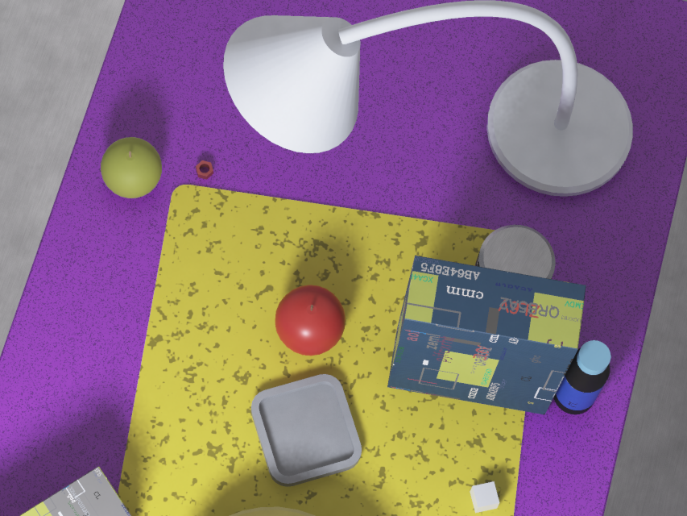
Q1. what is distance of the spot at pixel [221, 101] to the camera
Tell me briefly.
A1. 2.19 m.

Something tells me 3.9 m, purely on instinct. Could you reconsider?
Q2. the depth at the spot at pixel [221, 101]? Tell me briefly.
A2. That's 2.19 m.

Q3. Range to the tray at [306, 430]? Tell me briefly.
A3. Somewhere near 2.07 m.

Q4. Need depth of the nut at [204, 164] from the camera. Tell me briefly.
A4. The depth is 2.16 m.

